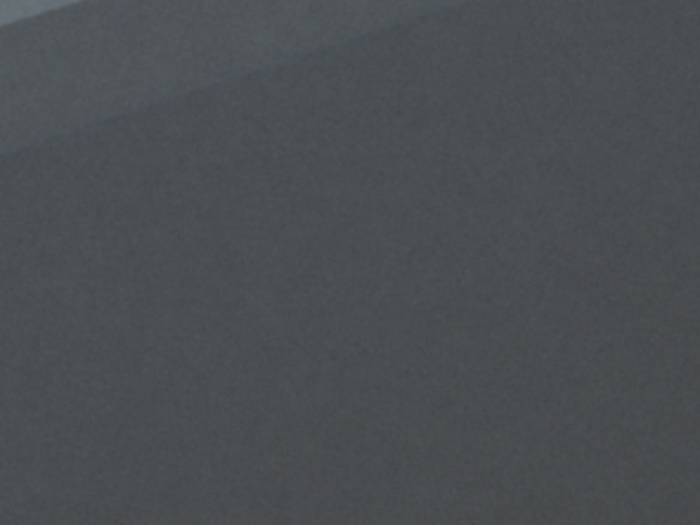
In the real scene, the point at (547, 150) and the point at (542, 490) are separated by 0.025 m, point to point.
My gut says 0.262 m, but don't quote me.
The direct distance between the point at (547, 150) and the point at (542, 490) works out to 0.025 m.
